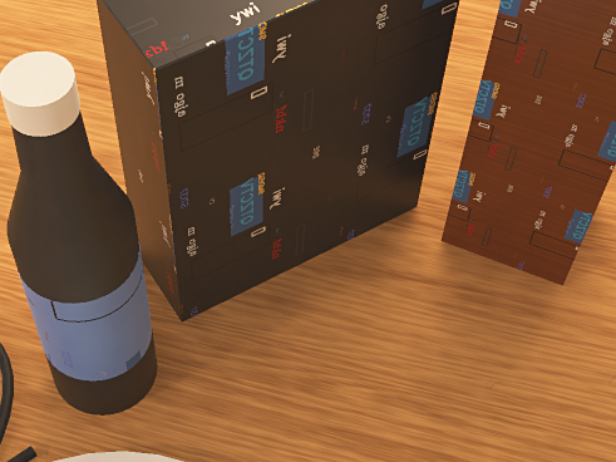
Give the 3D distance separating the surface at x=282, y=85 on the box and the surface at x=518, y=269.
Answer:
215 mm
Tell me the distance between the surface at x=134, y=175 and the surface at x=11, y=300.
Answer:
124 mm
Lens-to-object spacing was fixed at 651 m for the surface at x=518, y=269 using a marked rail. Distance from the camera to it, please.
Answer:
It looks closer to 651 mm, so I'd double-check that 651 m.
